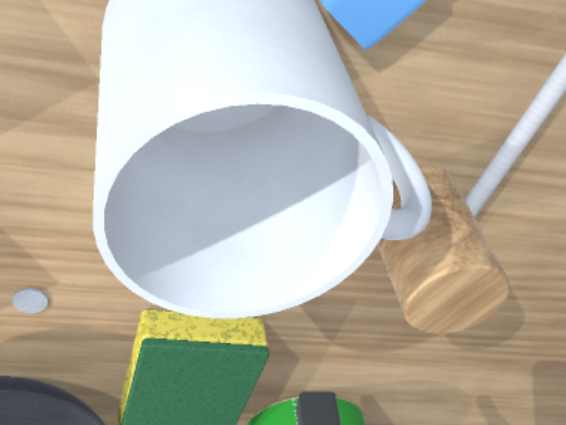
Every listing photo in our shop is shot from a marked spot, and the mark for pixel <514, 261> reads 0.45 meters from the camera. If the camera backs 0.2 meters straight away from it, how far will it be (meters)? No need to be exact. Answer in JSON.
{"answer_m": 0.65}

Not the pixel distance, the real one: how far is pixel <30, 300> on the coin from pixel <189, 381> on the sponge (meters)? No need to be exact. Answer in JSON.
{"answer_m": 0.12}

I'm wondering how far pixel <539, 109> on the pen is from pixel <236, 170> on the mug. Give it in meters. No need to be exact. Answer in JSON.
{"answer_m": 0.16}

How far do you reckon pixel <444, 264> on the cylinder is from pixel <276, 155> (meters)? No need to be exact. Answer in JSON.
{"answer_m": 0.1}

